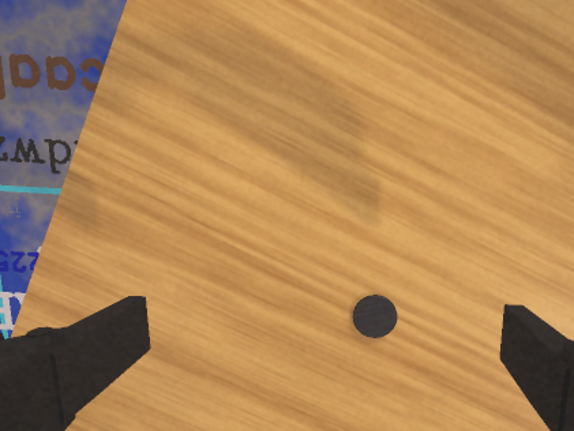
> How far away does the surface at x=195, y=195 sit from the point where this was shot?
Approximately 171mm.
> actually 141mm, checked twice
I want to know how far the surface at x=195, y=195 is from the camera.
141mm.
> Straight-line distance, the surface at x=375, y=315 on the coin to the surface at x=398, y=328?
10mm
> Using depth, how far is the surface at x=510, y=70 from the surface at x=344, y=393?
Straight line: 119mm.
